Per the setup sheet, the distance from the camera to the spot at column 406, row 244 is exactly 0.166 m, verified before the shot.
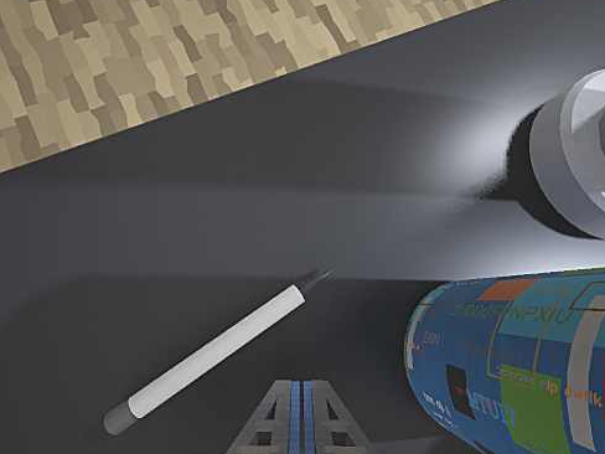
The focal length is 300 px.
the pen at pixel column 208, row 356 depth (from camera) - 0.129 m.
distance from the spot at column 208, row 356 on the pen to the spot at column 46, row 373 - 0.071 m.
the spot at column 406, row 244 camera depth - 0.166 m.
